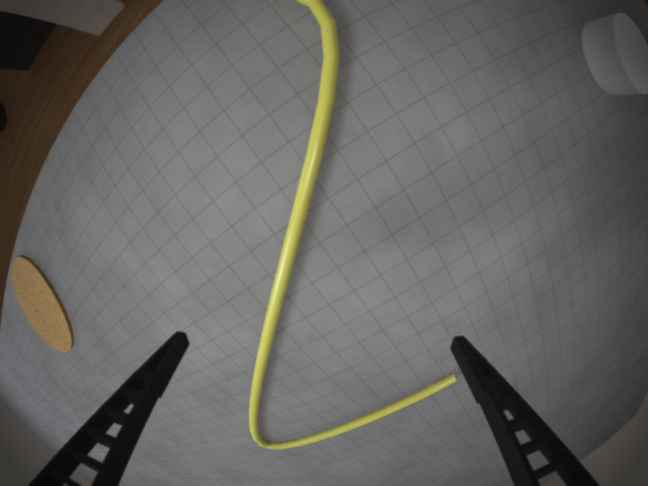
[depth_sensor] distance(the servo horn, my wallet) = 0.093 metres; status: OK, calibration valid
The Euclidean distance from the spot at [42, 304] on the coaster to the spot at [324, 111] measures 0.27 metres.
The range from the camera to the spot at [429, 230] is 0.12 metres.
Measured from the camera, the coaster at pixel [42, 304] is 0.15 metres away.
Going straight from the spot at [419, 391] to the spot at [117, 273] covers 0.2 metres.
